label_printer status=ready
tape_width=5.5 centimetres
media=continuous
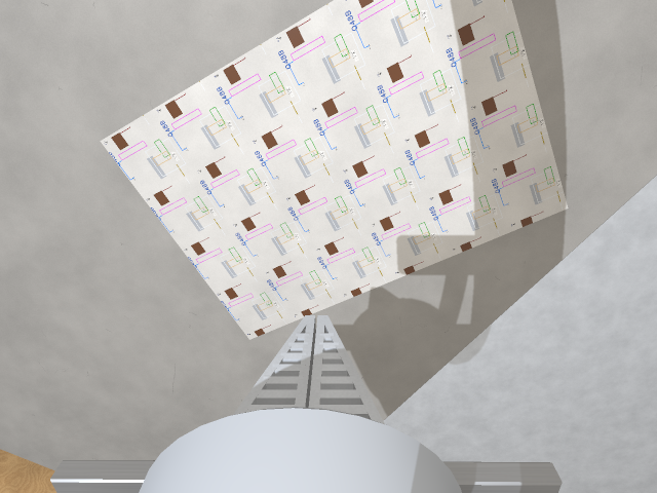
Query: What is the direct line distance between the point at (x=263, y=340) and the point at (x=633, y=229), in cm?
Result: 107.8 cm
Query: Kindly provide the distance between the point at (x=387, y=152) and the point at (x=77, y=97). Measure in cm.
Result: 22.7 cm
